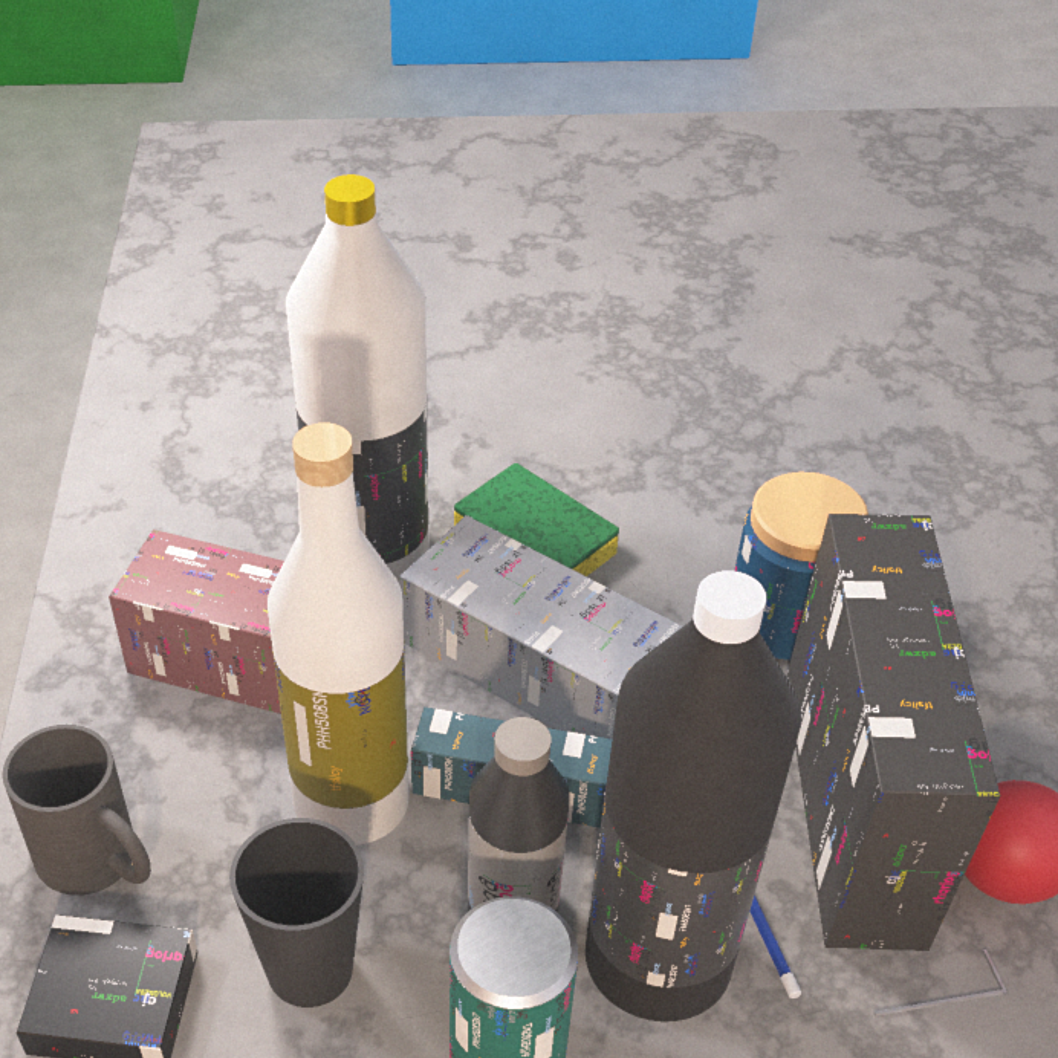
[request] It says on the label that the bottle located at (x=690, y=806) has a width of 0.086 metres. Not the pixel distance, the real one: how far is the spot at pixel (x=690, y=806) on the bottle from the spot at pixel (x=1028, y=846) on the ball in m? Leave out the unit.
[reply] 0.284
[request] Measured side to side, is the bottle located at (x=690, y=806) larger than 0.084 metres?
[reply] yes
